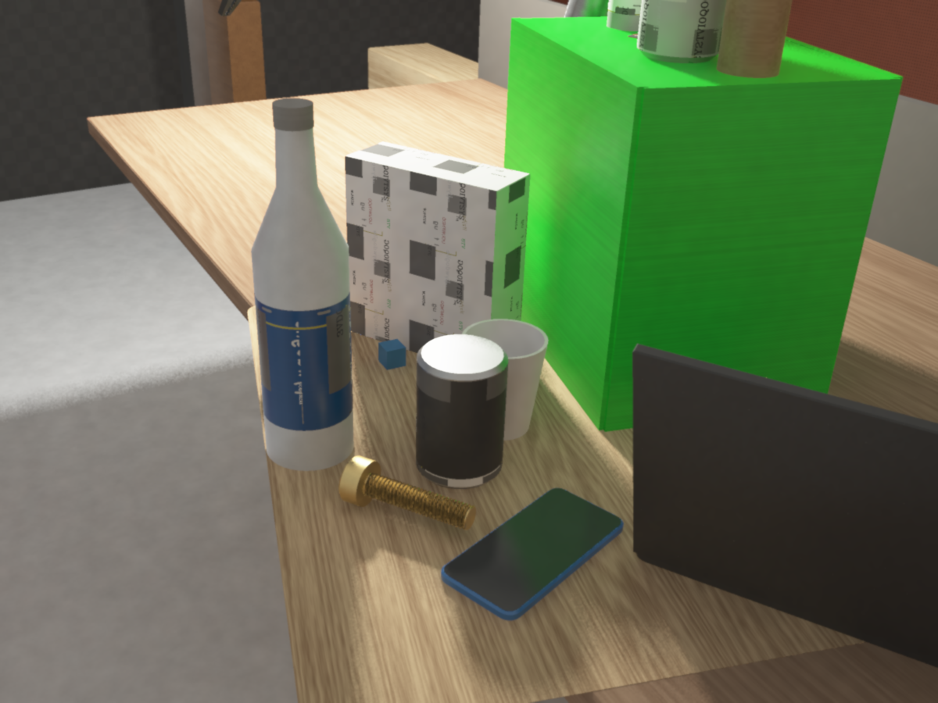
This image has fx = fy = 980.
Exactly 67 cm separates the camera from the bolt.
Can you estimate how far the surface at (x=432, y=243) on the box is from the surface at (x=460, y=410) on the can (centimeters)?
I get 20 cm.
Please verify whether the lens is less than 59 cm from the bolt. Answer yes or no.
No.
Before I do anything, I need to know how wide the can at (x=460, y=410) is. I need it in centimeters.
6 cm wide.
